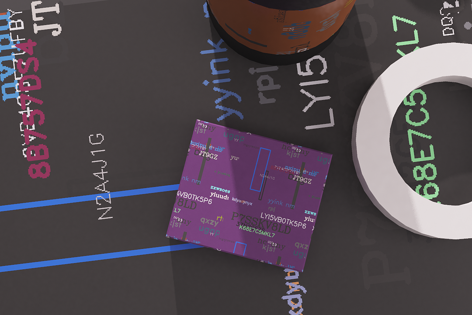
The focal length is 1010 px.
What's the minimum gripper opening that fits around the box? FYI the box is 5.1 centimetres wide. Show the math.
Physical size ≈ 5.1 cm (given)
Answer: 5.1 cm
